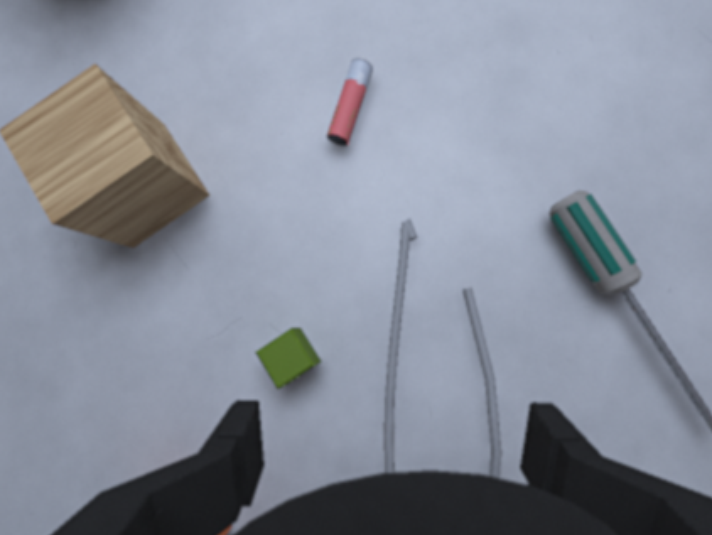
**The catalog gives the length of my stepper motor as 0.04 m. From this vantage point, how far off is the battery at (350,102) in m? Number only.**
0.235

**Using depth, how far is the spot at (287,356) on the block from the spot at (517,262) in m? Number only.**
0.141

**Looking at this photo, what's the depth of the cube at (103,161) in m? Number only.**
0.194

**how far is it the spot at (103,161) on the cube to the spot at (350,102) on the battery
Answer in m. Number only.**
0.134

